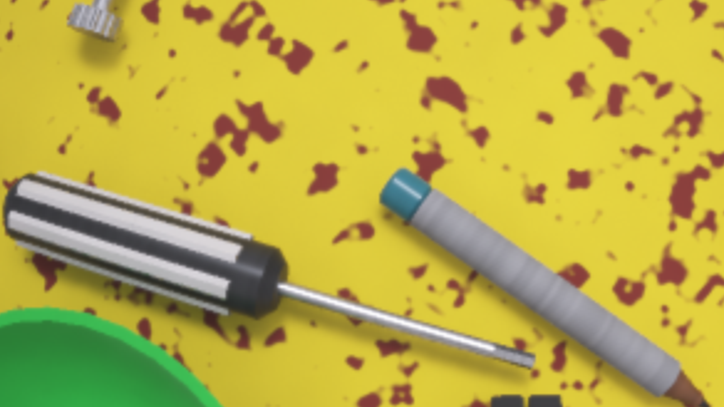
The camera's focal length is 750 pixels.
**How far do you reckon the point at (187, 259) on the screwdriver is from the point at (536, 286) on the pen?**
about 80 millimeters

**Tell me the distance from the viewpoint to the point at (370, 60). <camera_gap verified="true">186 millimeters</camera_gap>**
186 millimeters

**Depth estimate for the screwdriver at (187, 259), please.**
about 170 millimeters

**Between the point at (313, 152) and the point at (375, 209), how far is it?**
about 21 millimeters

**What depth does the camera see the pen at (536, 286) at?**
about 167 millimeters

